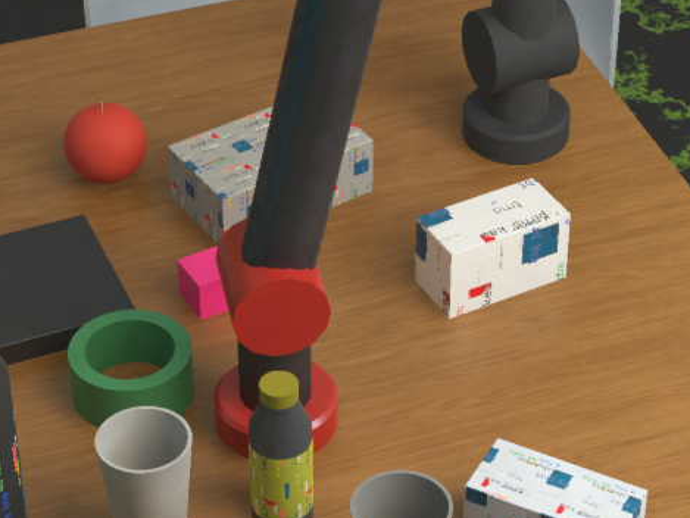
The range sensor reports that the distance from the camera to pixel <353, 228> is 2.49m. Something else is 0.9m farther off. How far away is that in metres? 3.39m.
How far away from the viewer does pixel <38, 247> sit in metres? 2.42m.
